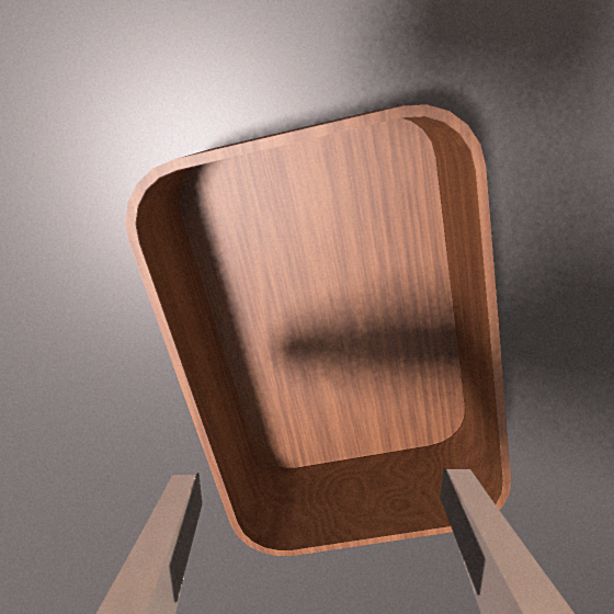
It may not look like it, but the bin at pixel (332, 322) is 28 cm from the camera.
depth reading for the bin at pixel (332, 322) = 28 cm
